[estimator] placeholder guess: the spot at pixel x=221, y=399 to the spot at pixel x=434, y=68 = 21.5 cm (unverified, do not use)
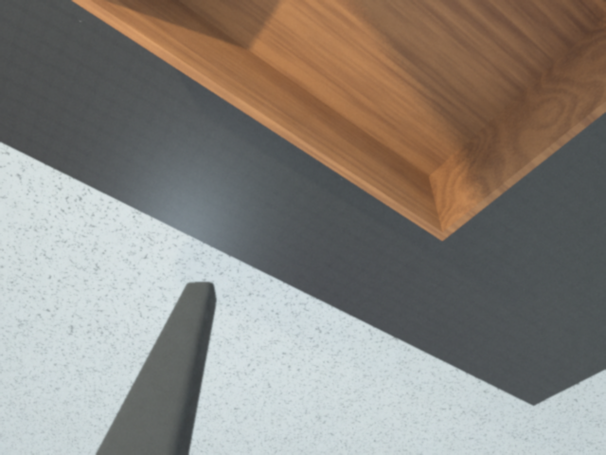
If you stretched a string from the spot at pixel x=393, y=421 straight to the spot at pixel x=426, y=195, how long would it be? approximately 203.4 cm
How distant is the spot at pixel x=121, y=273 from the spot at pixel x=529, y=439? approximately 190.2 cm
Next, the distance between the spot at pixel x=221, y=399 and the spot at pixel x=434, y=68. approximately 203.8 cm
